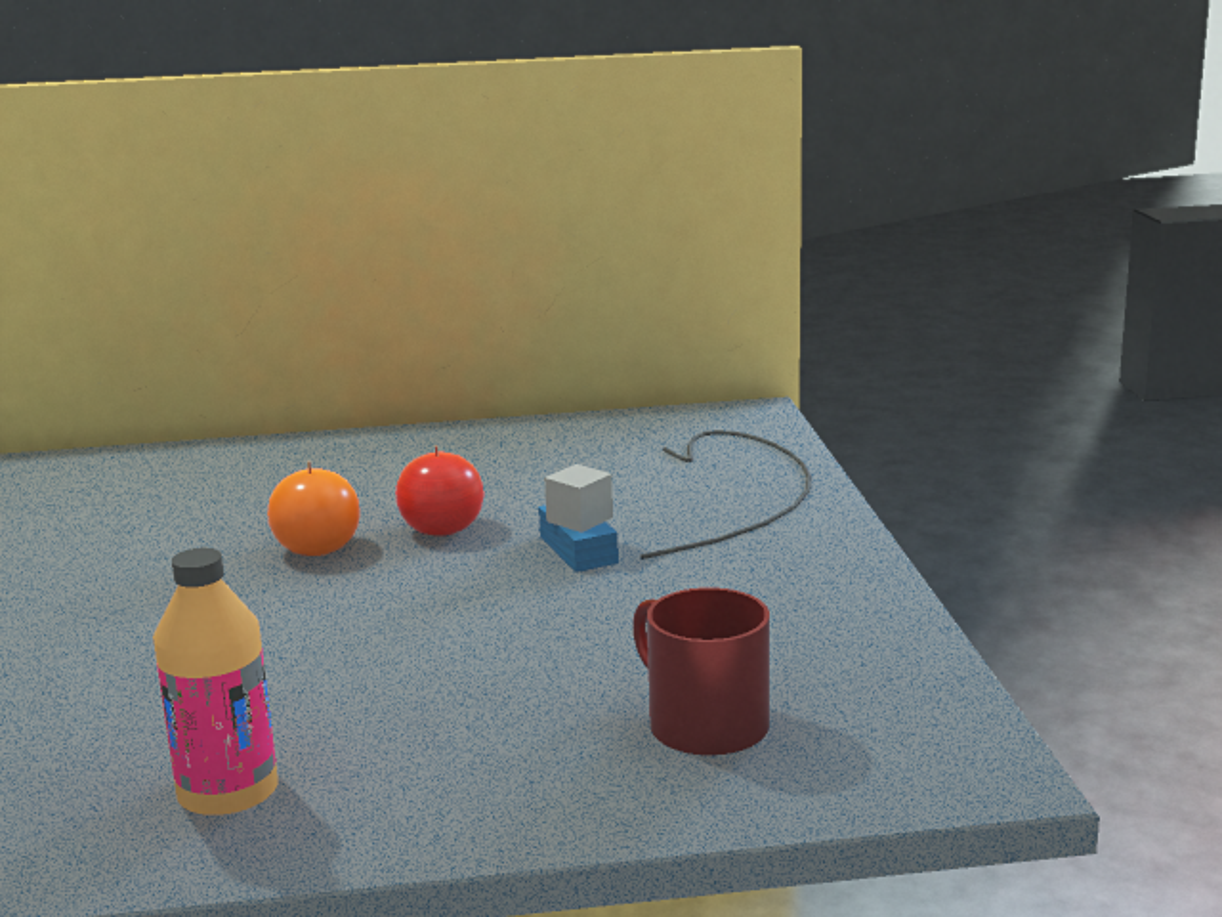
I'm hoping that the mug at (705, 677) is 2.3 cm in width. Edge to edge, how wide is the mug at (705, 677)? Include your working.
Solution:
Distance ≈ 106.0 cm
Endpoints: (650, 671), (768, 671)
Size in the image = 768 - 650 = 118 px
Focal length ≈ 1610 px
Real size = distance * size in the image / focal length = 106.0 * 118 / 1610 = 7.8 cm
